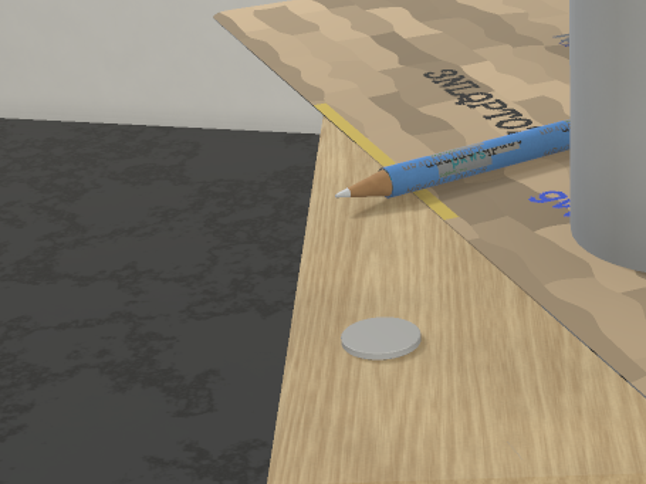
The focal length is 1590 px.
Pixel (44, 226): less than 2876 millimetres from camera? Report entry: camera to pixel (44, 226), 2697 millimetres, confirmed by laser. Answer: yes
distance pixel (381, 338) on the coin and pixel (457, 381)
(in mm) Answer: 25
